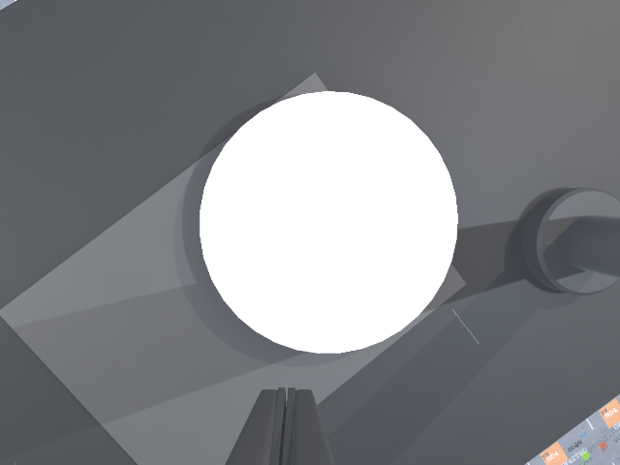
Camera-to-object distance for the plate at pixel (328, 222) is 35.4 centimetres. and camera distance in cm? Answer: 35.4 centimetres
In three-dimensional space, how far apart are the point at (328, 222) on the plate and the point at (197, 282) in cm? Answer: 11.3 centimetres
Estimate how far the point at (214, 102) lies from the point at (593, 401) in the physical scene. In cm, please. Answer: 41.9 centimetres
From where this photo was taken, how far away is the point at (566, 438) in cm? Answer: 147.7 centimetres
